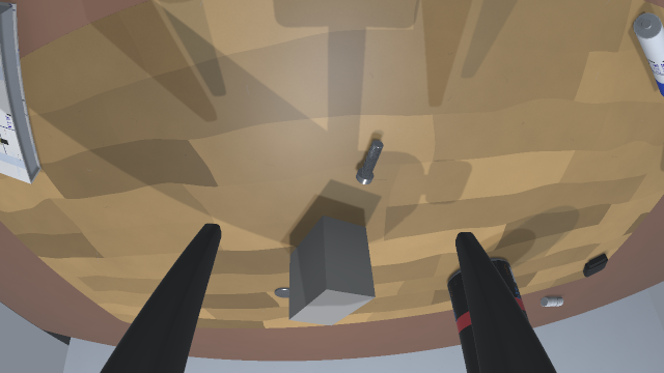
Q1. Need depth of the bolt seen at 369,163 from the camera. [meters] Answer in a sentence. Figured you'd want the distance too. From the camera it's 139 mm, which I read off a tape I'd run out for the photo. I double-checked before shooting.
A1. The camera is separated from the bolt seen at 369,163 by 0.139 m.

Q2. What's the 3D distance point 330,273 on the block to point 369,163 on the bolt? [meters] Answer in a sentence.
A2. From point 330,273 on the block to point 369,163 on the bolt it is 0.055 m.

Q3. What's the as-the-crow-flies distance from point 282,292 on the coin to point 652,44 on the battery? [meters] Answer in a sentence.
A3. A string stretched from point 282,292 on the coin to point 652,44 on the battery would measure 0.274 m.

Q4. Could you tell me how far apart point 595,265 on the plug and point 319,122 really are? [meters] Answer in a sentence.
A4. Between point 595,265 on the plug and point 319,122, the distance is 0.323 m.

